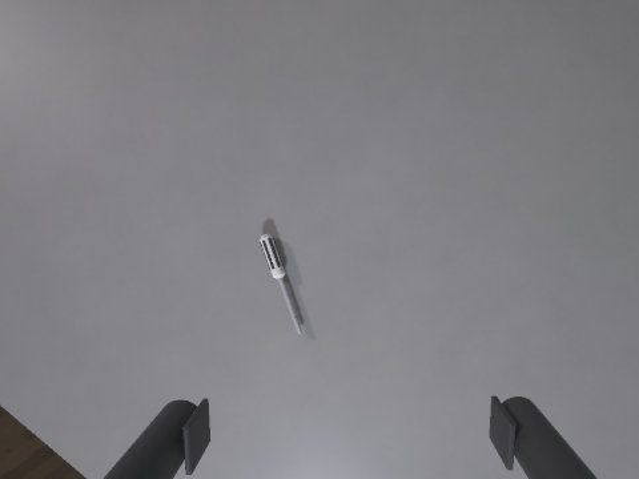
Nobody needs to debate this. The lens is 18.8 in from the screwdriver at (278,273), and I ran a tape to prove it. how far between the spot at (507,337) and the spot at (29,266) Straight line: 24.1 in.
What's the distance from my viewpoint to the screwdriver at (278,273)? 18.8 in from the camera.
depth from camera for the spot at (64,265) Depth: 20.3 in.
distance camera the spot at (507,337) 18.5 in from the camera.
